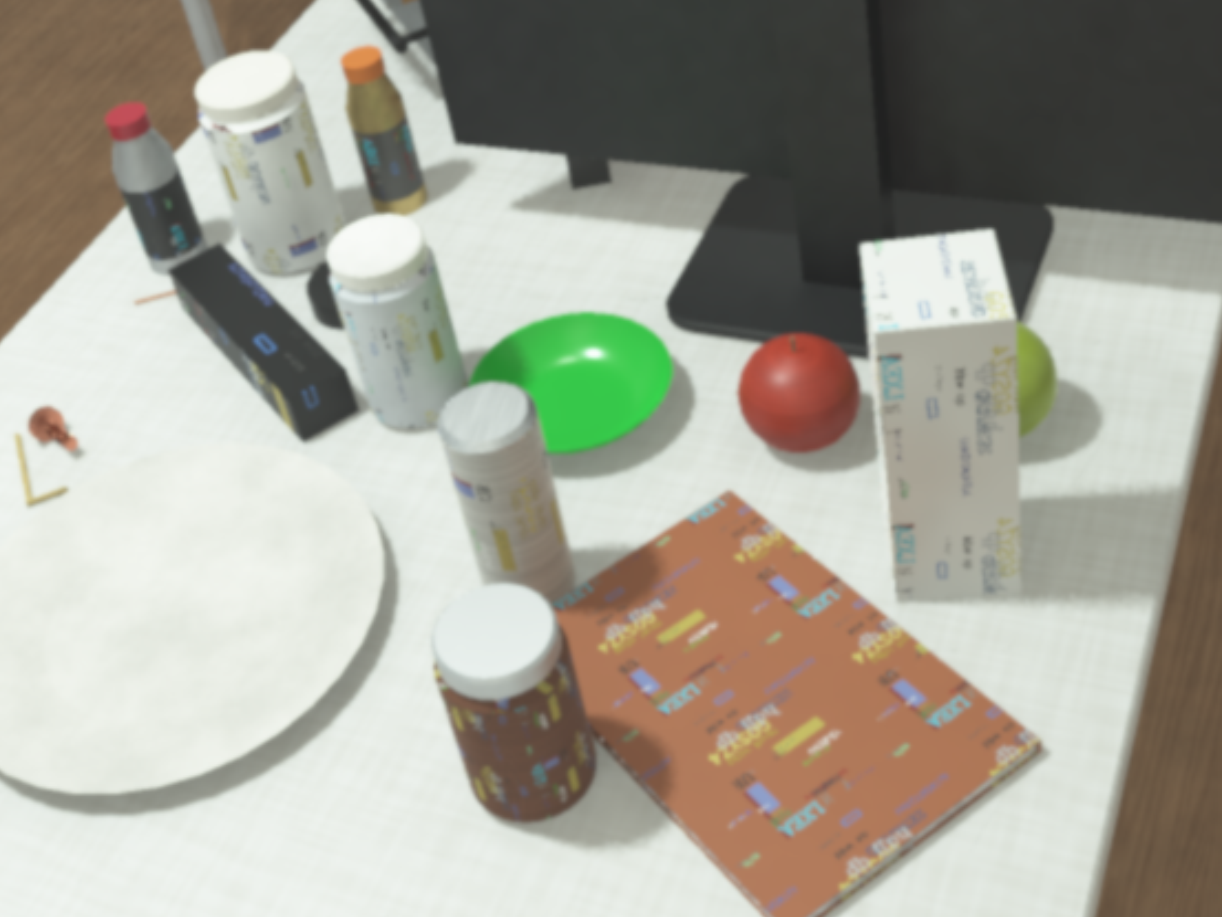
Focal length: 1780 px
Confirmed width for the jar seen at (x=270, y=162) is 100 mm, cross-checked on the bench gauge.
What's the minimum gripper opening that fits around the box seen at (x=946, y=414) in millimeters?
91 mm
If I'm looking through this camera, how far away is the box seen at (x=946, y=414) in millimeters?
1159 mm
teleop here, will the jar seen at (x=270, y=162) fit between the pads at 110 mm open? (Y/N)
Y
